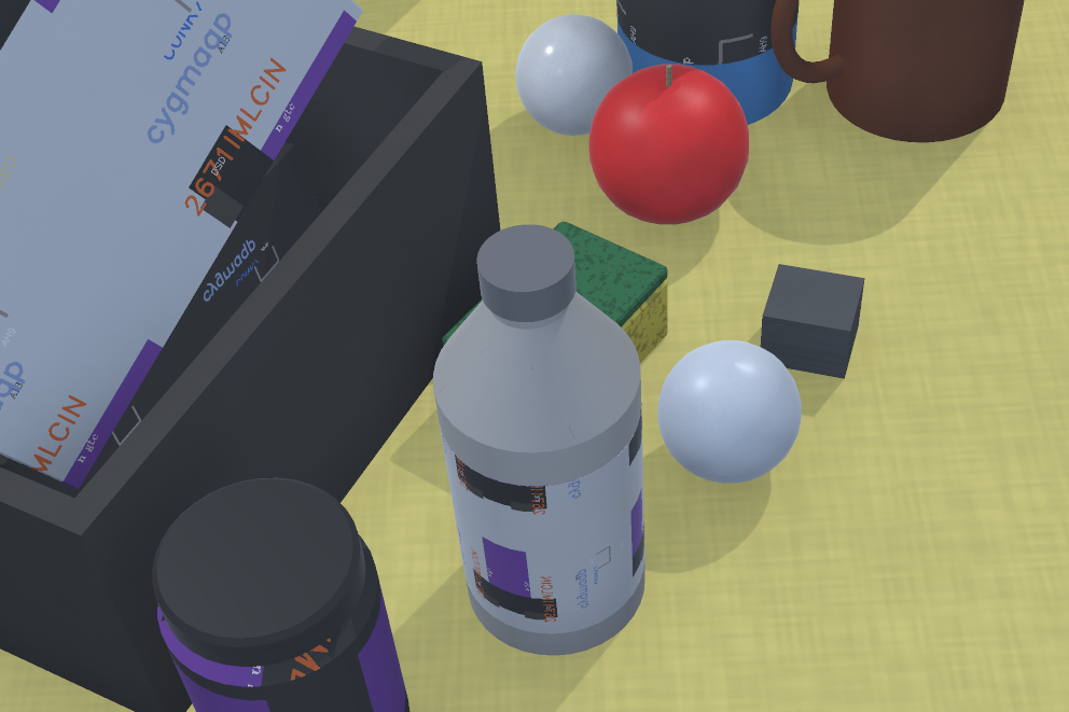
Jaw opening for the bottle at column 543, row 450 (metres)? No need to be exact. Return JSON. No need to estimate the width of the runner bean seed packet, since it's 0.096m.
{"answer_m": 0.07}
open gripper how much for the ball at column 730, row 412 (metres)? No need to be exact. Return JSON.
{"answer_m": 0.05}
